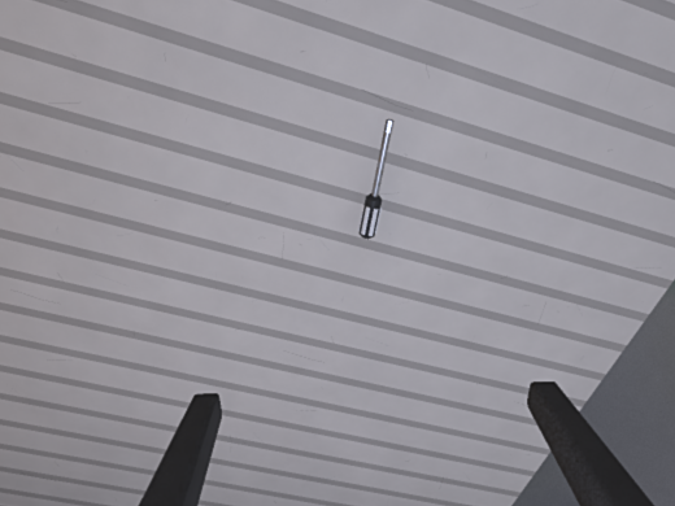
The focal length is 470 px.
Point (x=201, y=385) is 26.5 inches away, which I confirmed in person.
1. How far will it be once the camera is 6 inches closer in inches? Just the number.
20.5
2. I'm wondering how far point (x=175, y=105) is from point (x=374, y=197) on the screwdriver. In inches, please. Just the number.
9.1
